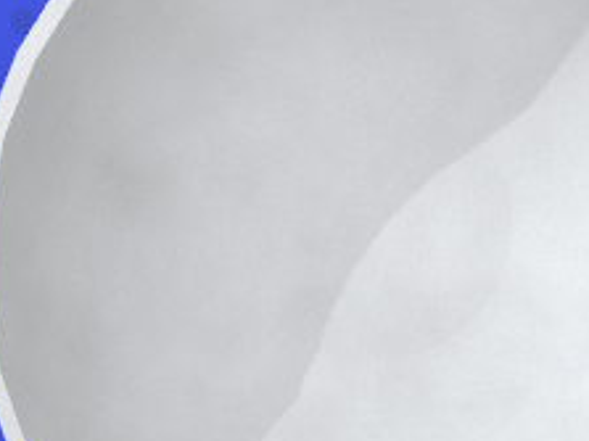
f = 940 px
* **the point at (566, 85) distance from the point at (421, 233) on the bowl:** 4.4cm
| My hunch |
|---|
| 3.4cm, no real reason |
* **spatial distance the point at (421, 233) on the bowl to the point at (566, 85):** 4.4cm
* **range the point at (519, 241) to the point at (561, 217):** 1.1cm
